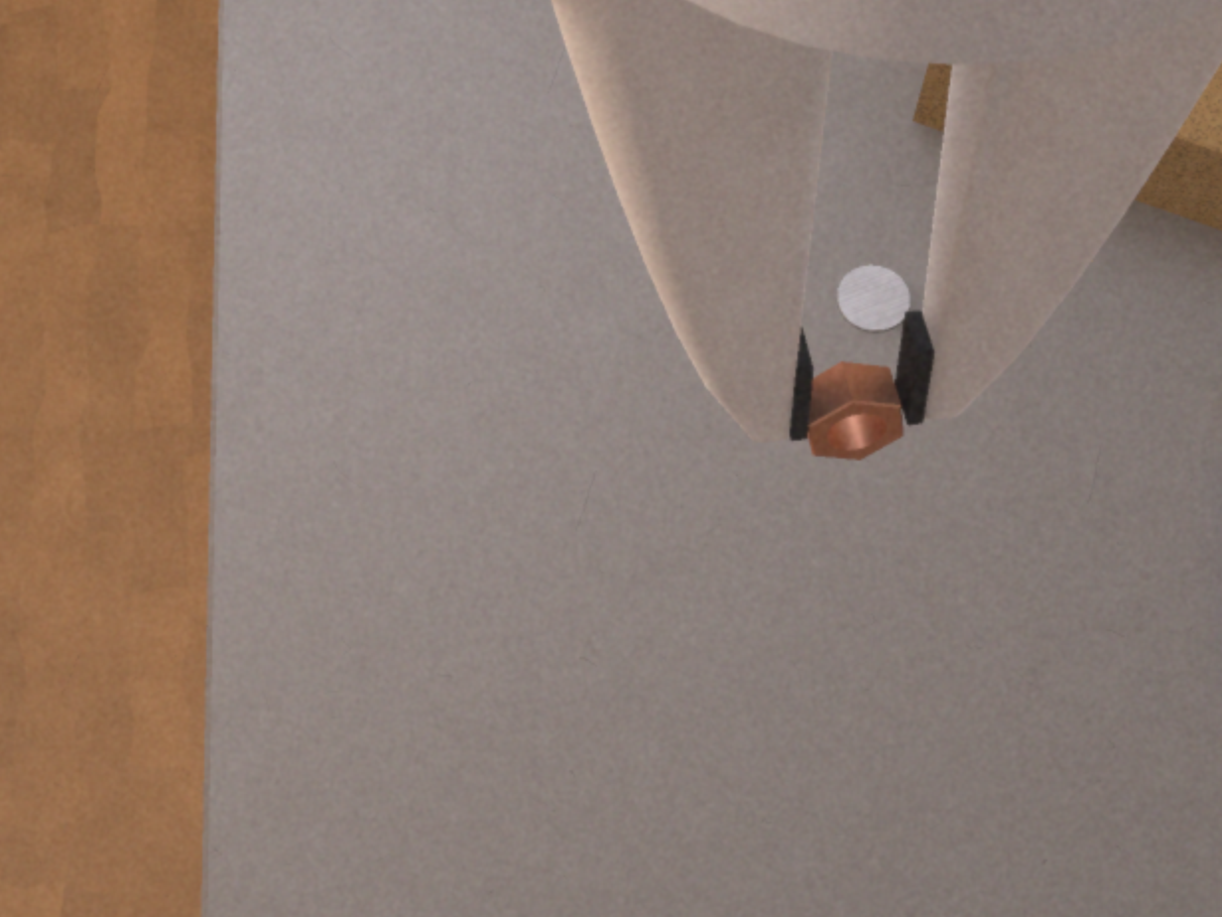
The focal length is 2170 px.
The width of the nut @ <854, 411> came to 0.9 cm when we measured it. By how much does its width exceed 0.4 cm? 0.5 cm
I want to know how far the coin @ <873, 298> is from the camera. approximately 48.4 cm
